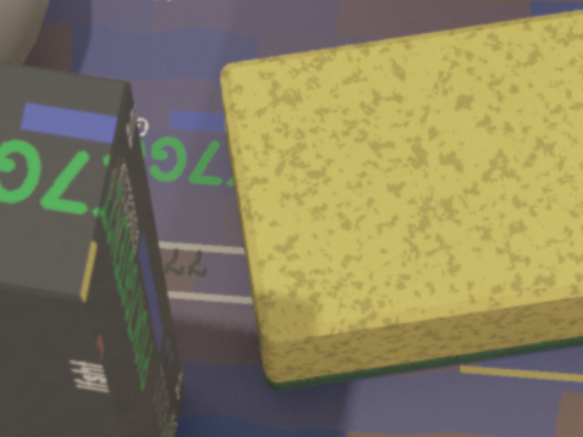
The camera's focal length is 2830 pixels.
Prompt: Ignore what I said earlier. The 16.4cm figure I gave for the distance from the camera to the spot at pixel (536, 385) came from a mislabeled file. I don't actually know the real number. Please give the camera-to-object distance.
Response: 62.9cm.

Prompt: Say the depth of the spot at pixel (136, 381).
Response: 53.5cm.

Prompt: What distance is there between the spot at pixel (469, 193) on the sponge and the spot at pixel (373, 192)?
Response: 2cm.

